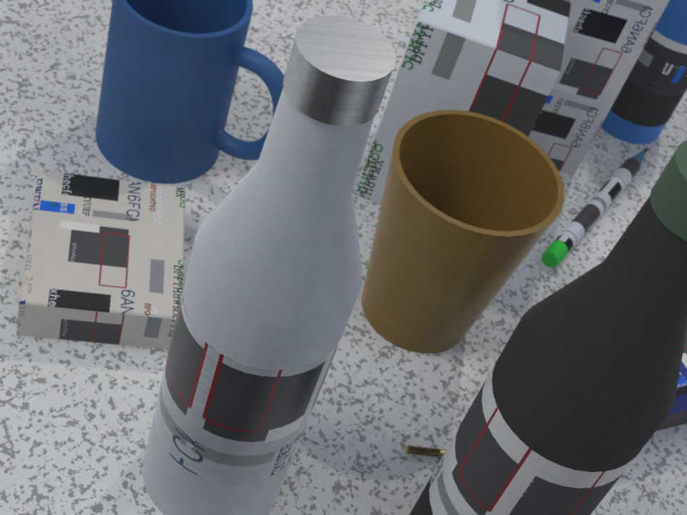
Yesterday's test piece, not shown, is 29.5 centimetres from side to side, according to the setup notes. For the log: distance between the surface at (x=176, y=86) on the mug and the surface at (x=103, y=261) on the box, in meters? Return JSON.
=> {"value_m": 0.094}
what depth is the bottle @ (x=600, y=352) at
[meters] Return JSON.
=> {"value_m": 0.375}
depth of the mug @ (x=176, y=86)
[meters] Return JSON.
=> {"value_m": 0.561}
